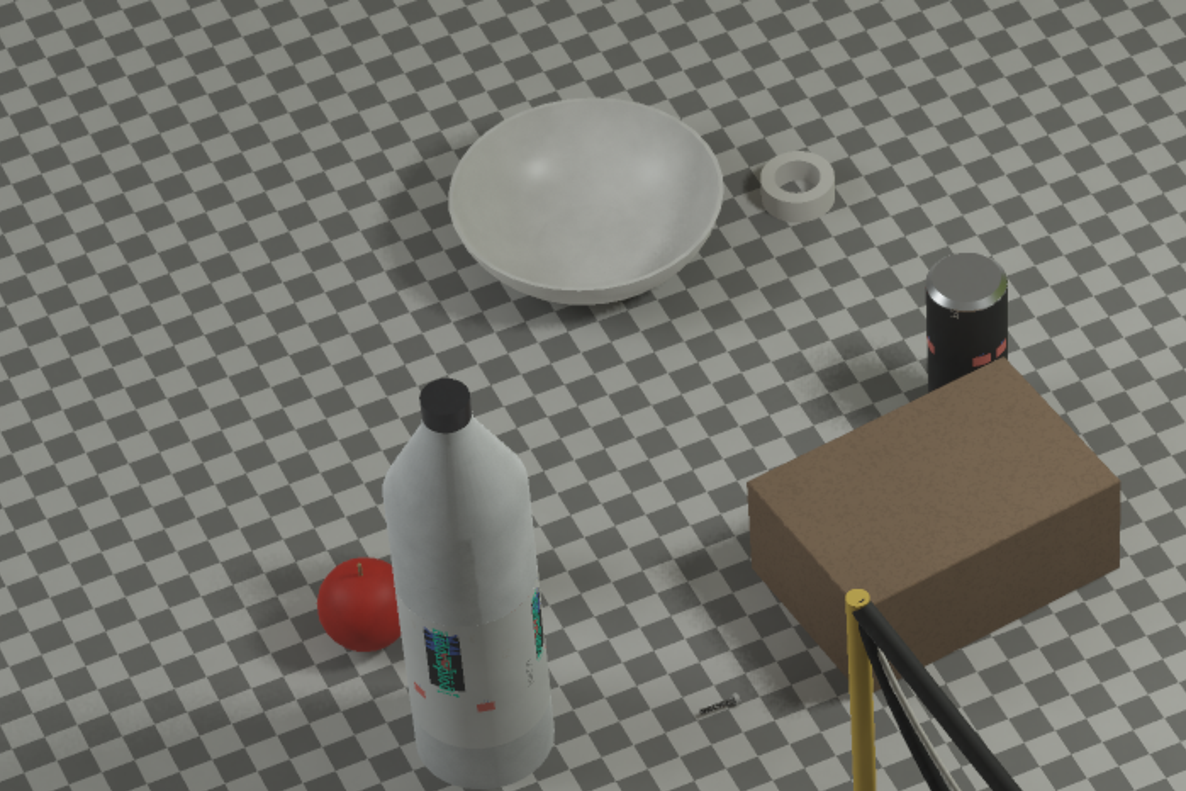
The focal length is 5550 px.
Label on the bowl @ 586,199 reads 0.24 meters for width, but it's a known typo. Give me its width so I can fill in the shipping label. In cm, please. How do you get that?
Distance from the camera: about 377.1 cm
Opposite edges: (450, 201), (721, 201)
Apparent span = 721 - 450 = 271 px
Actual span = distance from the camera * apparent span / focal length = 377.1 * 271 / 5550 = 18.4 cm
